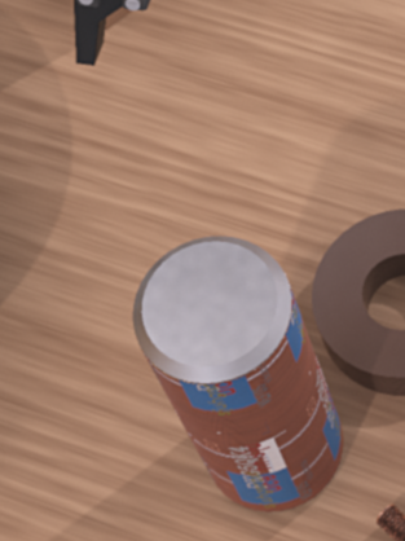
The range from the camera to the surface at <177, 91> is 901 mm.
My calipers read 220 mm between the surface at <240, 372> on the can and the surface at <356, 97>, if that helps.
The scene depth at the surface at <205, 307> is 703 mm.
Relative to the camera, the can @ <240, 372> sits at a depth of 694 mm.
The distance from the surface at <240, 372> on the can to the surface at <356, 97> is 220 mm.
